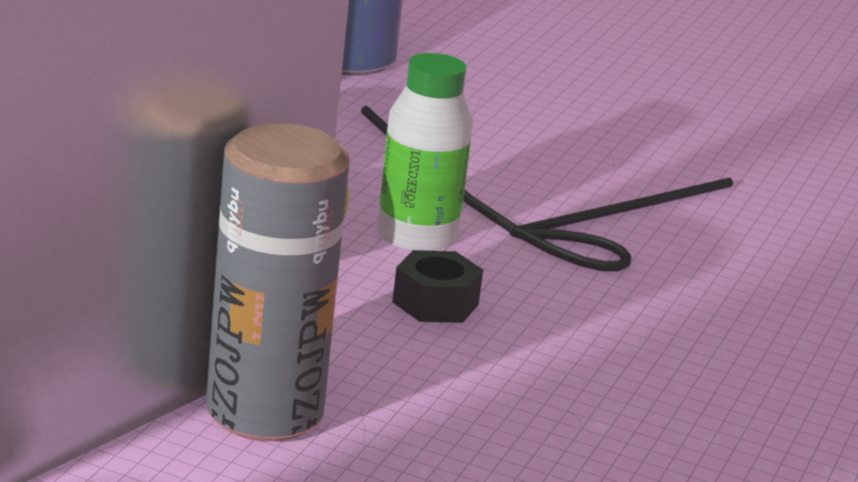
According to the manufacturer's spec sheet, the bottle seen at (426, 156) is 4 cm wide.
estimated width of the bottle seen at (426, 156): 4 cm.
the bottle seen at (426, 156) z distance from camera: 102 cm.
